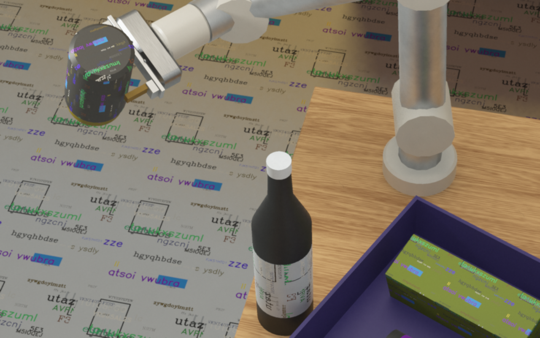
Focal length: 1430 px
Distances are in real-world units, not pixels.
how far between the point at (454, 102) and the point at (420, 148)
1.38 m
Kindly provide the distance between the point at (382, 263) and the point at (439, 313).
0.12 m
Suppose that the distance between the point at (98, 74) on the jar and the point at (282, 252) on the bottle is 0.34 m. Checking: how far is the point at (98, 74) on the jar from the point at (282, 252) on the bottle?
0.34 m
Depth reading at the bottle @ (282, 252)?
1.77 m
